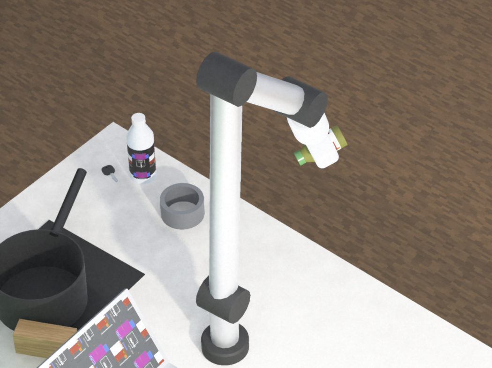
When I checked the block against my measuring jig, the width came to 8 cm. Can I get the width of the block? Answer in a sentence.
You said it's 8 cm.

